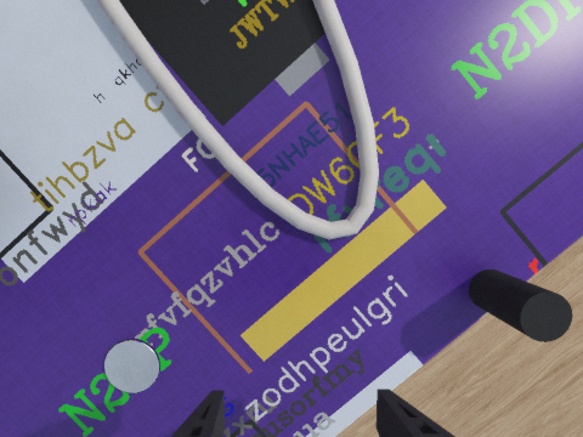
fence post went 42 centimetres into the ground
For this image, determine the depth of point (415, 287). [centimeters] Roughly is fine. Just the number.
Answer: 15
